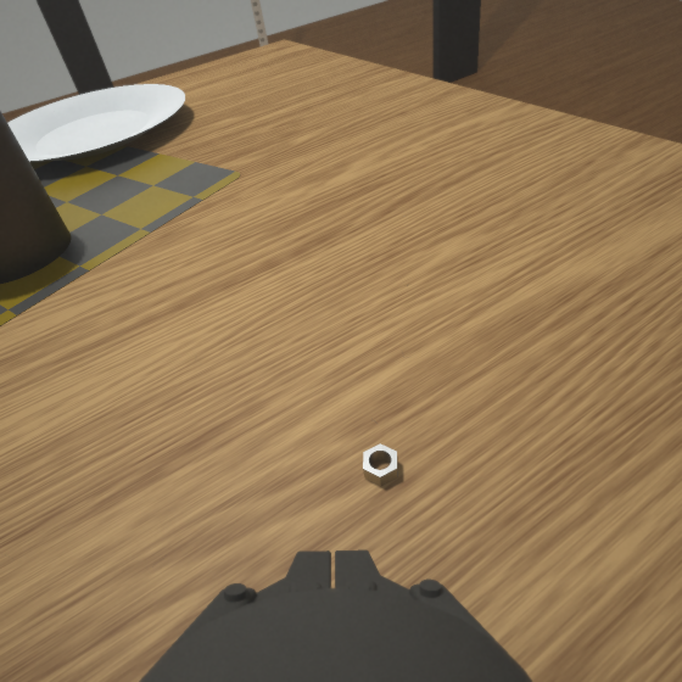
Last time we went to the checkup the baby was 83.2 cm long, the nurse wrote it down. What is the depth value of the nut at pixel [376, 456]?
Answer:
Roughly 19.7 cm
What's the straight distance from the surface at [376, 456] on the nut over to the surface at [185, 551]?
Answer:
Roughly 7.8 cm
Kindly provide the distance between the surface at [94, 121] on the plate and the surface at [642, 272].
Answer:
Roughly 56.3 cm
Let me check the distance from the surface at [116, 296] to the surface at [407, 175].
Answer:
Roughly 22 cm
